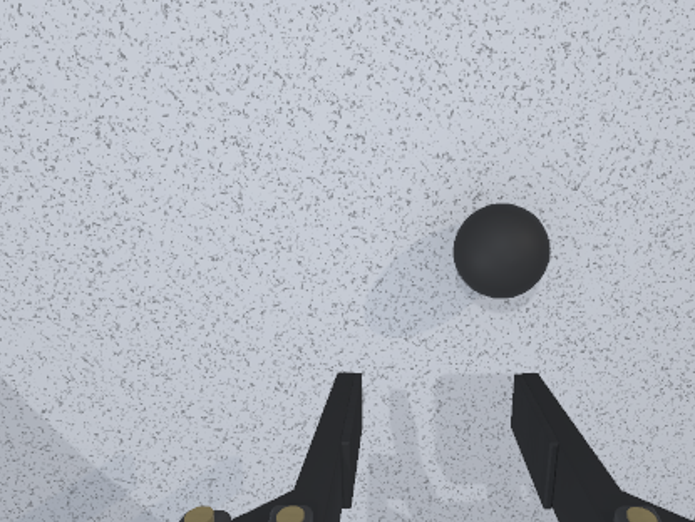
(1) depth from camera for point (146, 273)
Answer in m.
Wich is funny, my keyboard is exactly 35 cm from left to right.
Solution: roughly 0.222 m
